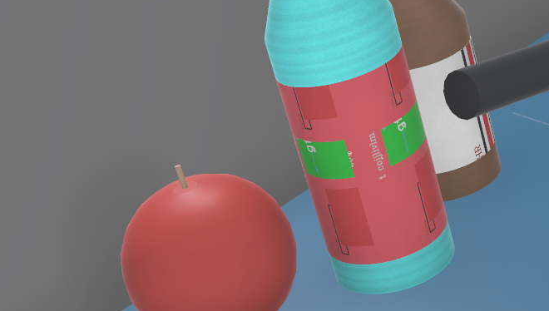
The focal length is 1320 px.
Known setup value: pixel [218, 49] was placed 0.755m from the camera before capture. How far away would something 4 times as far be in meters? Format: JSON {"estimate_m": 3.02}
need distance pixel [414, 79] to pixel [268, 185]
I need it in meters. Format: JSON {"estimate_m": 0.125}
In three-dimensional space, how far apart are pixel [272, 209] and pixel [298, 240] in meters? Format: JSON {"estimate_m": 0.103}
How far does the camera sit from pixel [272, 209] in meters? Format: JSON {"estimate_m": 0.655}
